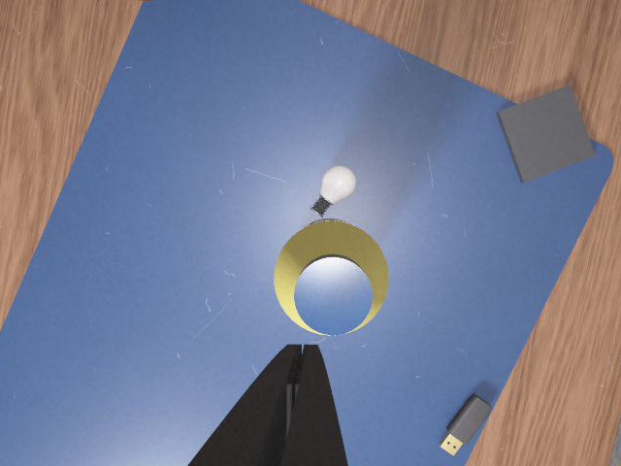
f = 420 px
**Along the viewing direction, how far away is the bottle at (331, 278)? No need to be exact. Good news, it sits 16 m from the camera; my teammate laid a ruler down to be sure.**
I think there's been a mix-up: it looks like 16 cm, not 16 m.

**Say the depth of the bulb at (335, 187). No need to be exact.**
28 cm

